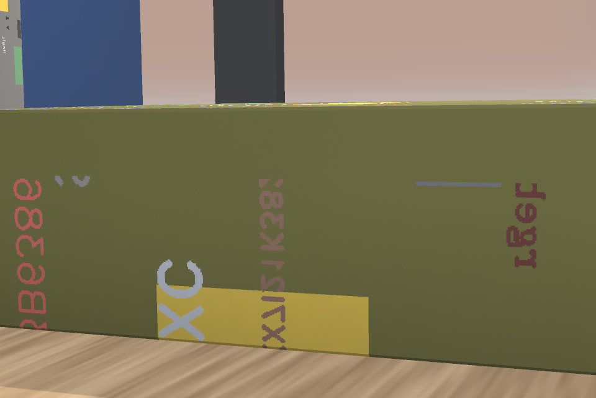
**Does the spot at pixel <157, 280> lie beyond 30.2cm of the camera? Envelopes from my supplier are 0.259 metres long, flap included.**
no

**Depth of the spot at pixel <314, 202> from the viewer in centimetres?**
24cm

